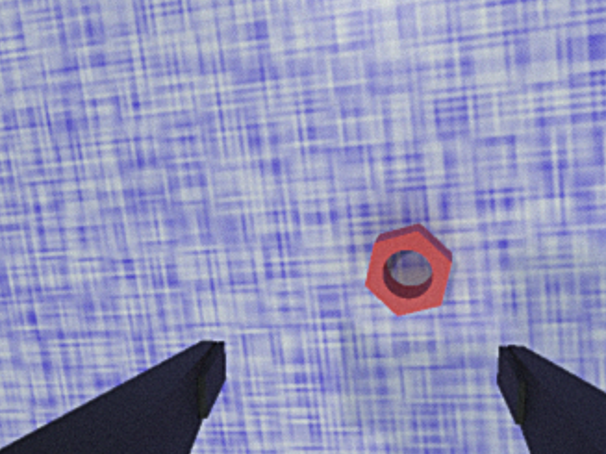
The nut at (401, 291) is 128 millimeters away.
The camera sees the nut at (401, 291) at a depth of 128 millimeters.
